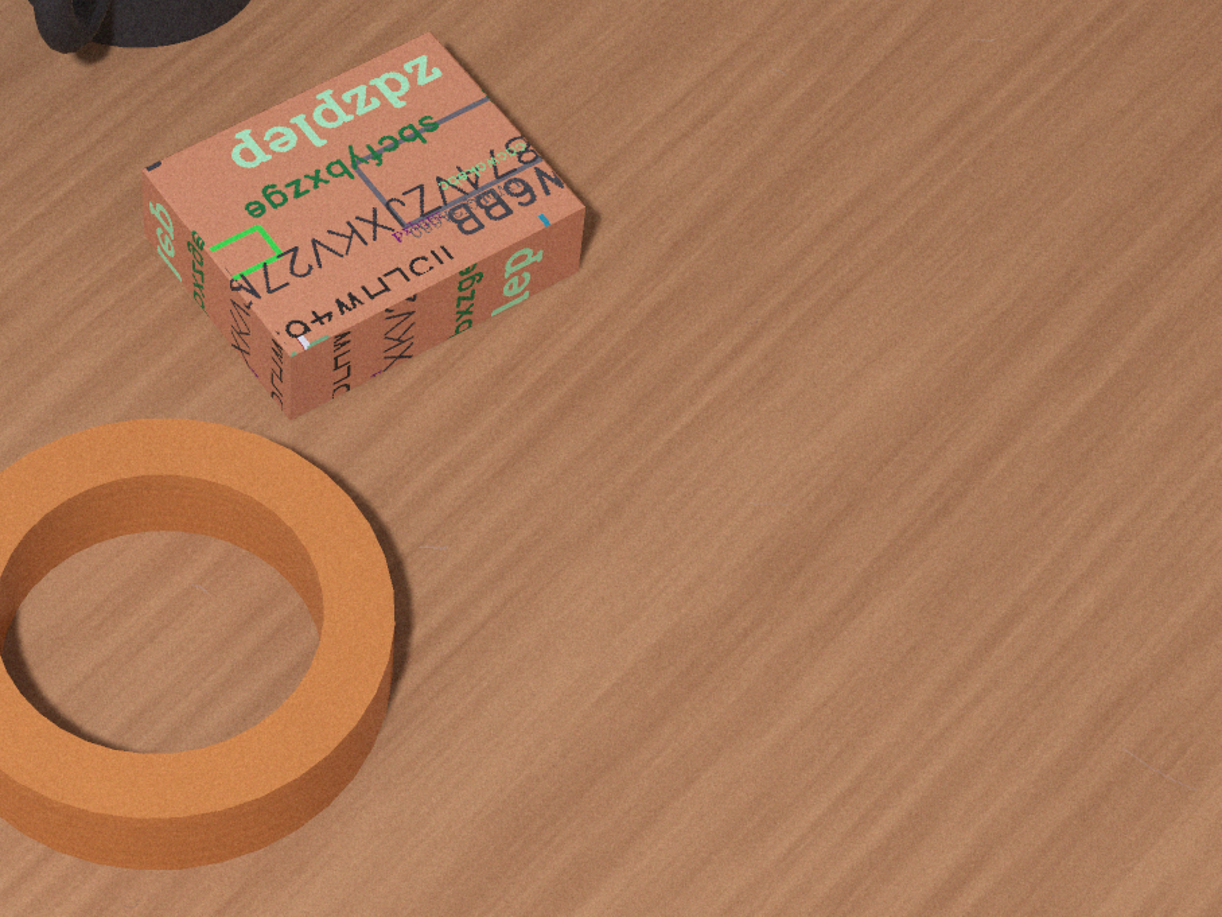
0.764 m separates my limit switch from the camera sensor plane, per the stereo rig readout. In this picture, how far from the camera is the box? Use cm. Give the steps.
Actual span ≈ 9.2 cm
Opposite edges: (199, 303), (522, 136)
Span in pixels = √((522 - 199)² + (303 - 136)²) = 364 px
Focal length ≈ 3470 px
Depth = focal length × actual span / span in pixels = 3470 × 9.2 / 364 = 87.7 cm
